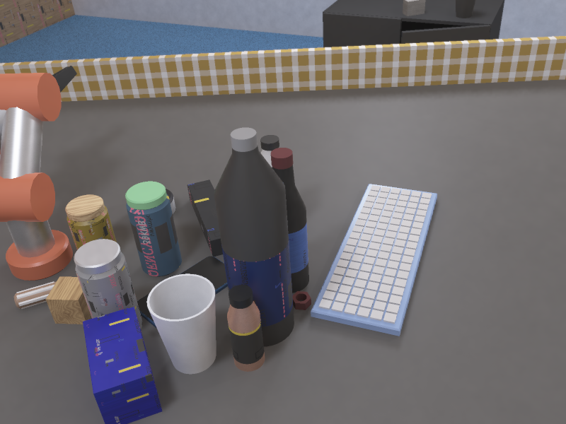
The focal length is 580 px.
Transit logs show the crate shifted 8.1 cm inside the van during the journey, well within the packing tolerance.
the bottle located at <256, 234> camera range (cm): 69.9
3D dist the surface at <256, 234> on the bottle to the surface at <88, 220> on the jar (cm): 35.5
